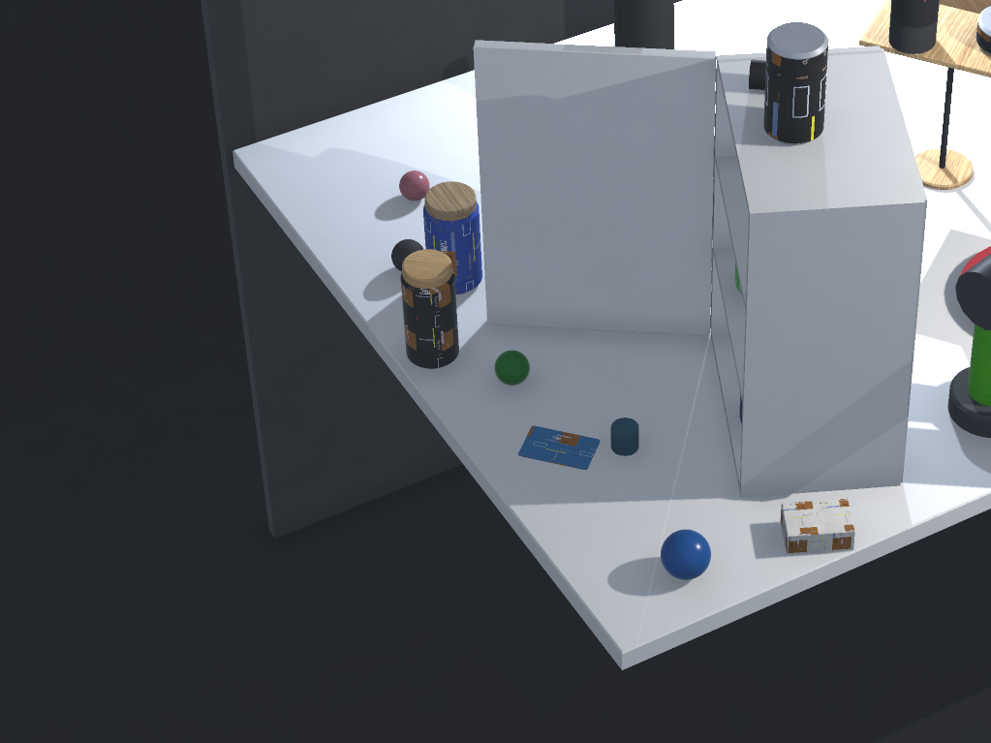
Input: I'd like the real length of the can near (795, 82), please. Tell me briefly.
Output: Along its longest axis, the can near (795, 82) measures 0.4 feet.
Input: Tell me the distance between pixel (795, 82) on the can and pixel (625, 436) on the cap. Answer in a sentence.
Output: The distance from pixel (795, 82) on the can to pixel (625, 436) on the cap is 1.7 feet.
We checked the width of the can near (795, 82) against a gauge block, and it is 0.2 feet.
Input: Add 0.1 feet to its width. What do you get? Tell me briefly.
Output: That would be 0.3 feet.
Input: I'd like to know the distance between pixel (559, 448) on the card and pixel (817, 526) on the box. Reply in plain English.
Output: Straight-line distance, pixel (559, 448) on the card to pixel (817, 526) on the box: 1 foot.
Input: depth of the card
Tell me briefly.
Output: The depth at the card is 10.1 feet.
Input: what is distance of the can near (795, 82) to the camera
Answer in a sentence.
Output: The distance from the camera to the can near (795, 82) is 9.1 feet.
